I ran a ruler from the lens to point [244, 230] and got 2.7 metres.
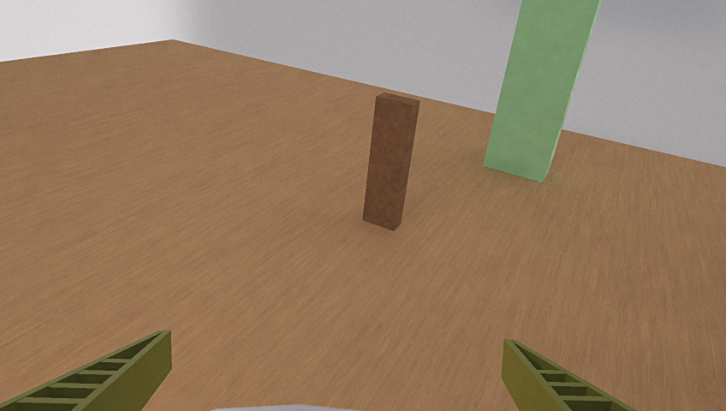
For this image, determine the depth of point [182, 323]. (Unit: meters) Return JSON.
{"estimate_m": 2}

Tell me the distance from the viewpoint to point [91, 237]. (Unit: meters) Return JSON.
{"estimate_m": 2.5}

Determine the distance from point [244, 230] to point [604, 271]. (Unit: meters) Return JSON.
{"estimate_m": 2.1}

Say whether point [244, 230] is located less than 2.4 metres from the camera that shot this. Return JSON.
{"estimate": false}

